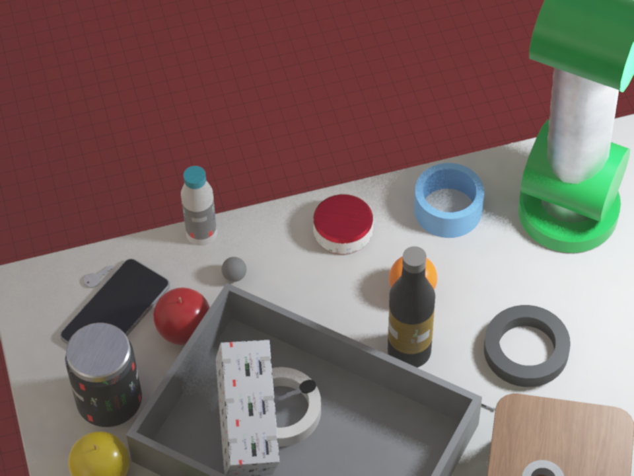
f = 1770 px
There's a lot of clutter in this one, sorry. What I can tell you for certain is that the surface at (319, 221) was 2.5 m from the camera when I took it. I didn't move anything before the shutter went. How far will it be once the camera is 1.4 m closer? 1.1 m
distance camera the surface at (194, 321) 2.38 m
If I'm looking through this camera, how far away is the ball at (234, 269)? 2.46 m
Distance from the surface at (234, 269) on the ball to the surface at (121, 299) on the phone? 0.16 m
